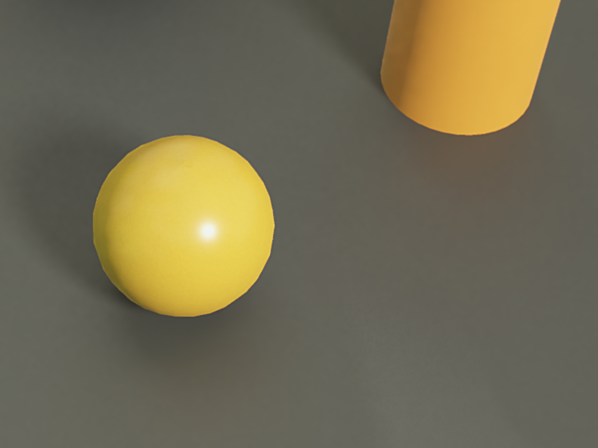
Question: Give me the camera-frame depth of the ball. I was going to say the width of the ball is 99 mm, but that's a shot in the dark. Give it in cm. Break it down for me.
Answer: Physical size ≈ 4.2 cm
Edges: (93, 225), (274, 225)
Apparent size = 274 - 93 = 181 px
Focal length ≈ 1700 px
Distance = focal length · physical size / apparent size = 1700 · 4.2 / 181 = 39.4 cm
